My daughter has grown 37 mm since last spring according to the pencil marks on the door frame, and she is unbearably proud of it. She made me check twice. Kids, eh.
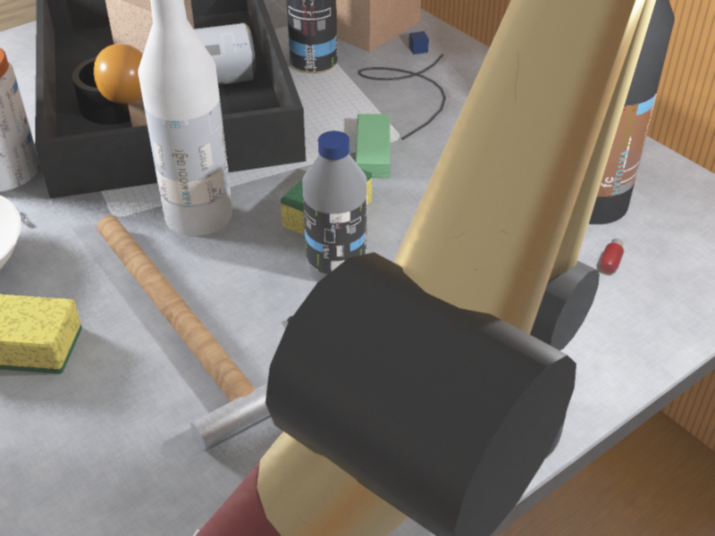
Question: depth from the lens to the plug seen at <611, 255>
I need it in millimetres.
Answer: 982

